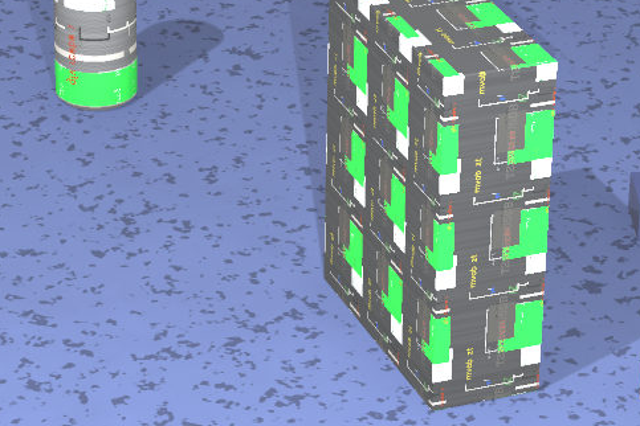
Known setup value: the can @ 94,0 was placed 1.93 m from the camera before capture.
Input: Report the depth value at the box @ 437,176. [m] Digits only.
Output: 1.58
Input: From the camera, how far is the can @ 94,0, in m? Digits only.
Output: 1.93
